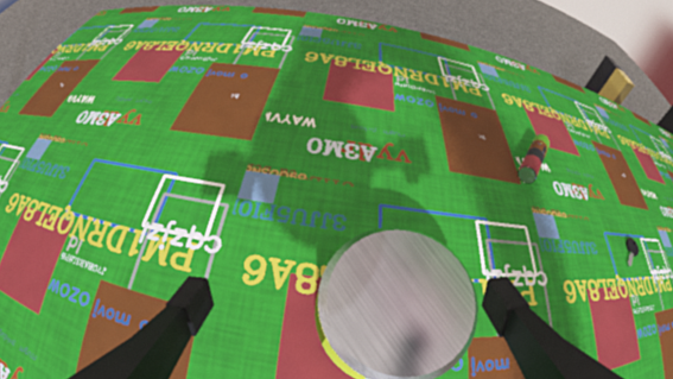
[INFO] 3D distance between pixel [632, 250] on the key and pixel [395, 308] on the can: 28 cm
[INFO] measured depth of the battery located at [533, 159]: 24 cm
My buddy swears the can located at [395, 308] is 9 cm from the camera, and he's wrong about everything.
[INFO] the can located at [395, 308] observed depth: 14 cm
